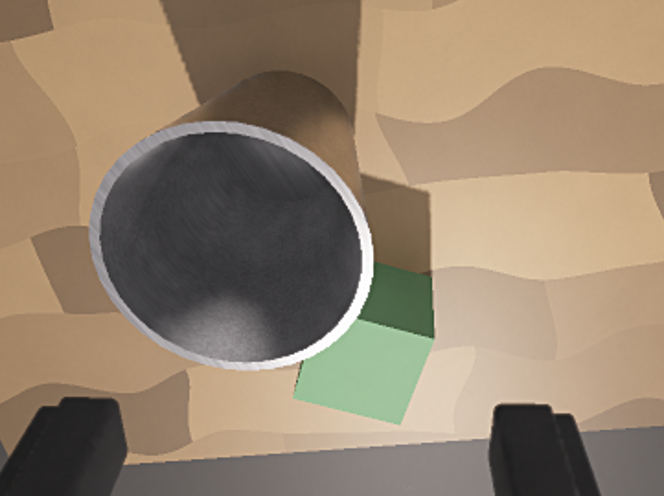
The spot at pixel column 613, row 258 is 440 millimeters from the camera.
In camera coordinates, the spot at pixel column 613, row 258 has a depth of 440 millimeters.
